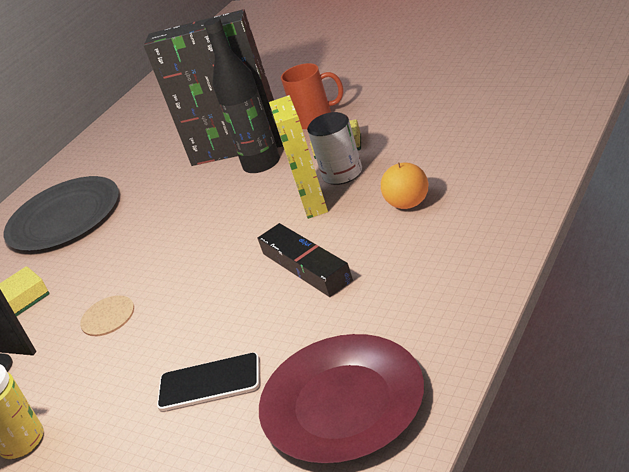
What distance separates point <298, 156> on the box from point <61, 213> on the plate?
0.58 m.
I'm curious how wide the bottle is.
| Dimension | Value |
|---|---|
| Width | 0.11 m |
0.11 m.
